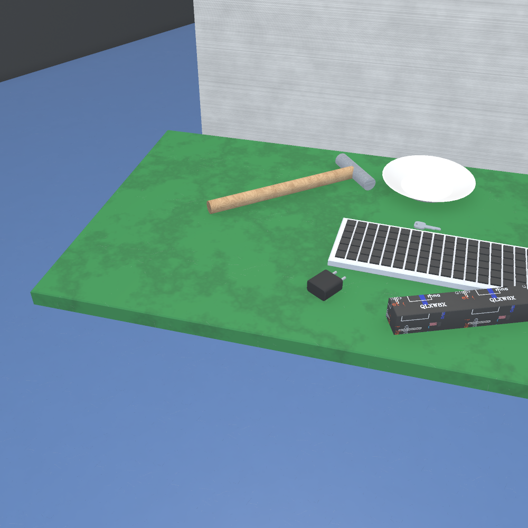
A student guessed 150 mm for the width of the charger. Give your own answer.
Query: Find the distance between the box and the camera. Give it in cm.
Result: 90.7
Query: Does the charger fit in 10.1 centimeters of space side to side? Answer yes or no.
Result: Yes.
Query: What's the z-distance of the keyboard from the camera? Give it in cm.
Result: 103.8
